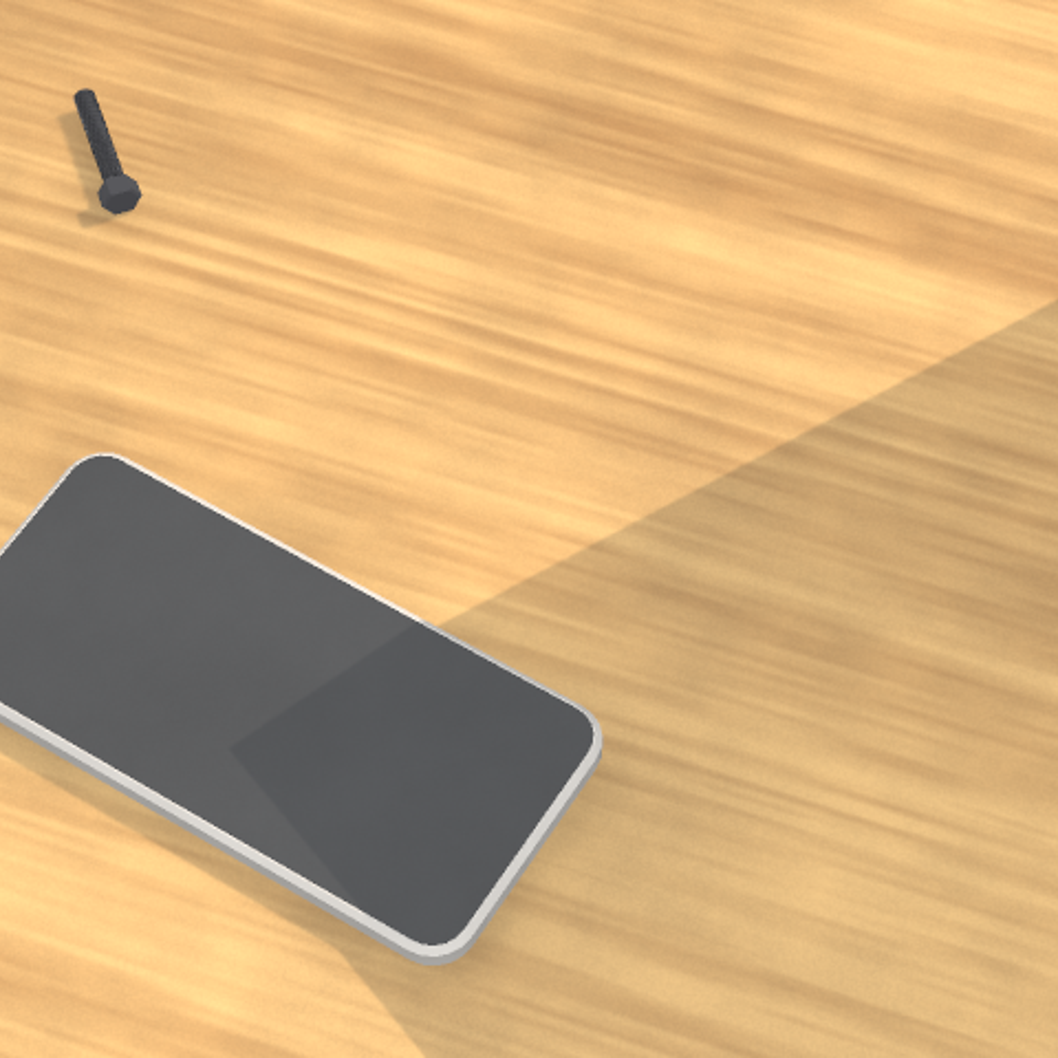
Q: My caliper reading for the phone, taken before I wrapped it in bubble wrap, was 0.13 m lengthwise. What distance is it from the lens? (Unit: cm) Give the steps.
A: Physical span ≈ 13.0 cm (as stated)
Edge pixels: (2, 546), (534, 855)
Apparent span = √((534 − 2)² + (855 − 546)²) = 615 px
Focal length ≈ 3350 px
Depth = focal length × physical span / apparent span = 3350 × 13.0 / 615 = 70.8 cm
